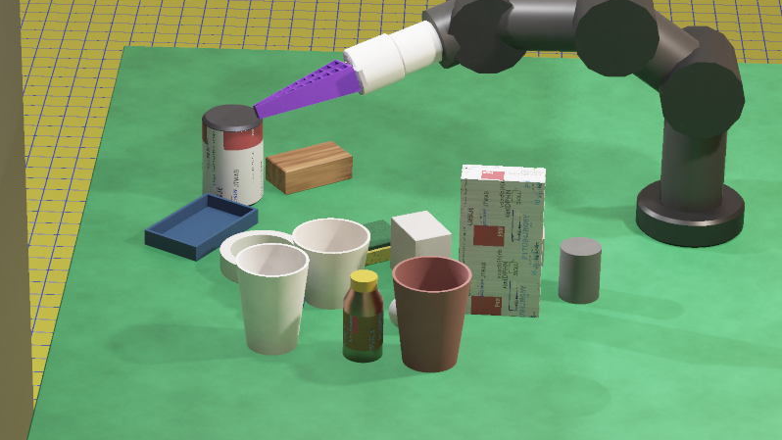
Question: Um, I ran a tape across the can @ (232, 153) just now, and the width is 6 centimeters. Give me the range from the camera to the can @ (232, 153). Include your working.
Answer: True span ≈ 6.0 cm (as stated)
Opposite edges: (202, 155), (263, 155)
Apparent span = 263 - 202 = 61 px
Focal length ≈ 3360 px
Depth = focal length * true span / apparent span = 3360 * 6.0 / 61 = 330.5 cm
